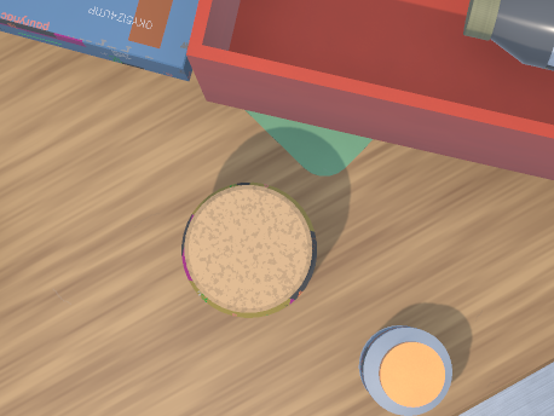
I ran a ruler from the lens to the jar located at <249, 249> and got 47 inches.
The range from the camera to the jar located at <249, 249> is 47 inches.
